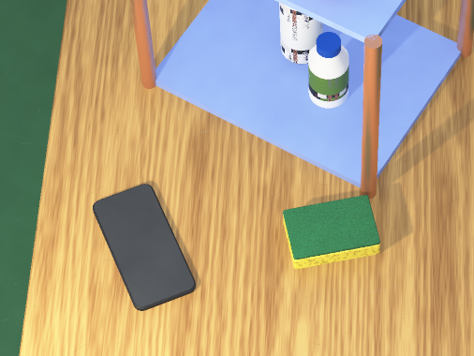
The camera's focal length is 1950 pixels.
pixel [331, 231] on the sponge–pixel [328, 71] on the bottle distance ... 0.7 feet
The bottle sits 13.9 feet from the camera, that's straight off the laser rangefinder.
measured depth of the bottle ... 13.9 feet
